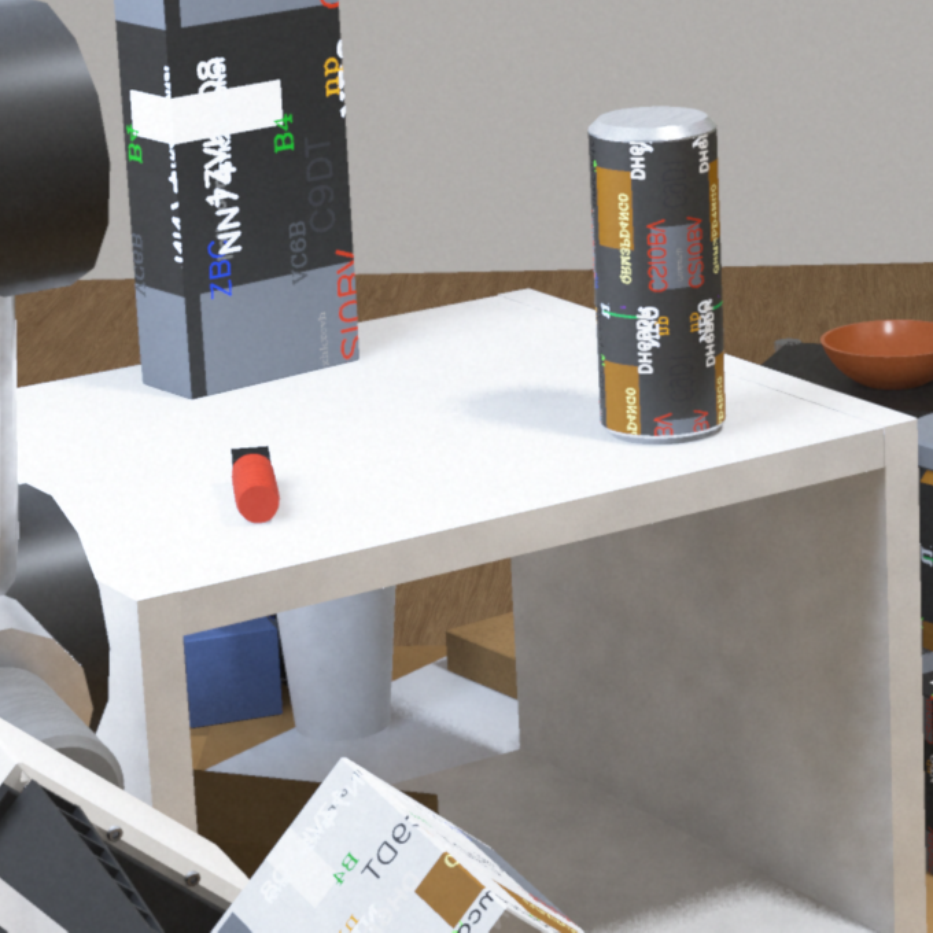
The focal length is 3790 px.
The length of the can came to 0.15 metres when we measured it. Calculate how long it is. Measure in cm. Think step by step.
Real size ≈ 15.0 cm, as given
Answer: 15.0 cm
